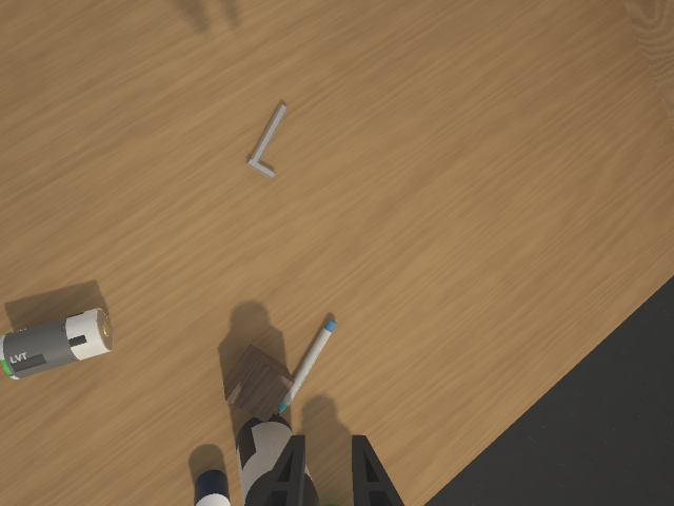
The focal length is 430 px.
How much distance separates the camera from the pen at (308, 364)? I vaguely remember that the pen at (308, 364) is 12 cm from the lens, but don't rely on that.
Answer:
37.7 cm
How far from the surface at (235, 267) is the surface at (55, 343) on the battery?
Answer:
13.4 cm
